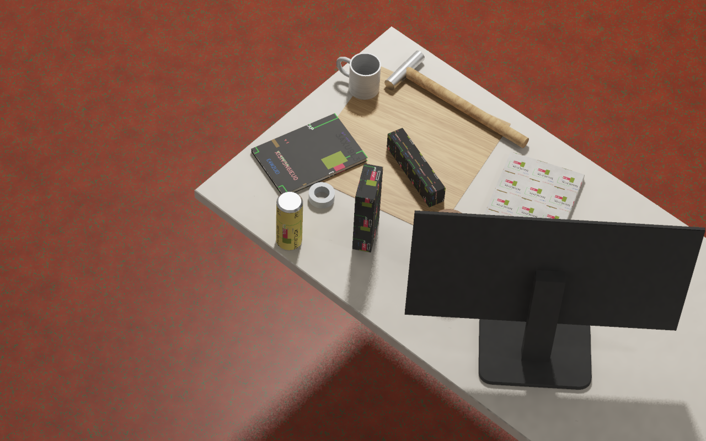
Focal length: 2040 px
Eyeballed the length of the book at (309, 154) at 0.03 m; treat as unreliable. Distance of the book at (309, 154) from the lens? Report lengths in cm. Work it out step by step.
Actual size ≈ 20.3 cm
Endpoints: (266, 173), (351, 136)
Apparent size = √((351 - 266)² + (173 - 136)²) = 93 px
Distance from the camera = focal length × actual size / apparent size = 2040 × 20.3 / 93 = 445.3 cm
